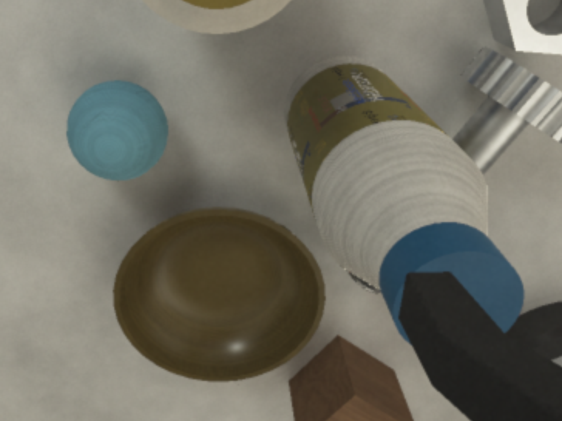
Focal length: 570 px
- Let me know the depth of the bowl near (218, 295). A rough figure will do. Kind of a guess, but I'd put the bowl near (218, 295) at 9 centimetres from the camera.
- 30 centimetres
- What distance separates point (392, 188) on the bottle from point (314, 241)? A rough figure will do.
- 14 centimetres
